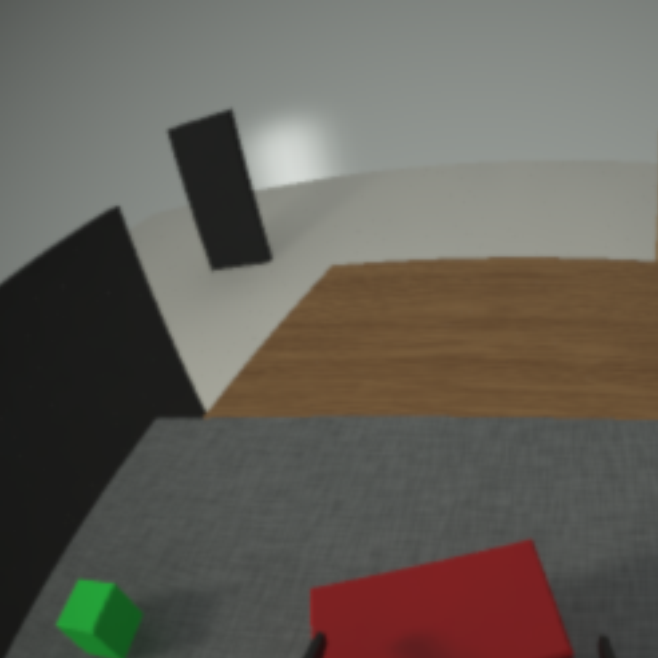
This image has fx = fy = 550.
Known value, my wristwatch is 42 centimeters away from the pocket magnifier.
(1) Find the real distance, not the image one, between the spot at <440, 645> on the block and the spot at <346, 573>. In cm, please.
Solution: 9.4
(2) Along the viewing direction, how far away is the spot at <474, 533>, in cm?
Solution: 24.3
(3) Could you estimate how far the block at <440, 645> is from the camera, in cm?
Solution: 15.6
